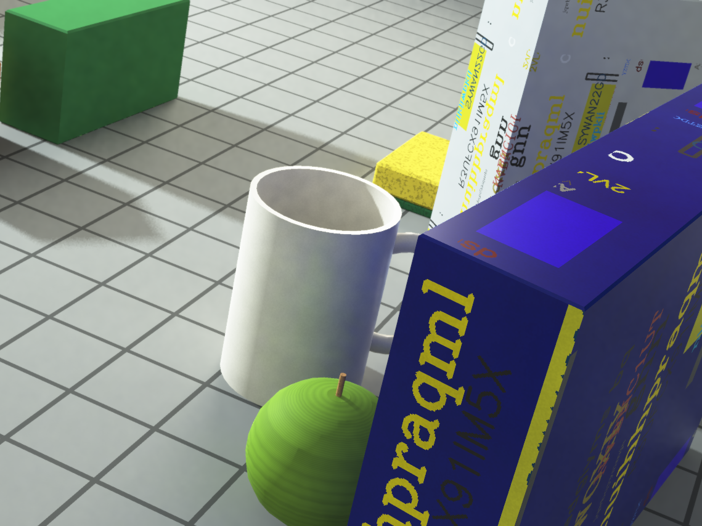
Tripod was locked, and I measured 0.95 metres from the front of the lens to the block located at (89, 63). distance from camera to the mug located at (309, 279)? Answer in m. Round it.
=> 0.64 metres.
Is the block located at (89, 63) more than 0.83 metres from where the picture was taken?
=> Yes
